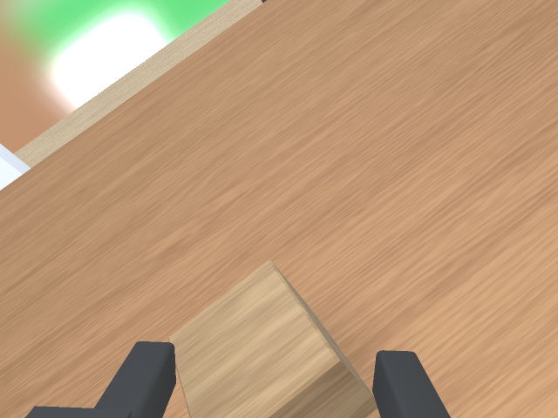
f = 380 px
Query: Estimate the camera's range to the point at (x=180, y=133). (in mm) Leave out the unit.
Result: 391
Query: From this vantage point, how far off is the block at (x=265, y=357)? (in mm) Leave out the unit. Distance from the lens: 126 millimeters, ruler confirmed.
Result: 126
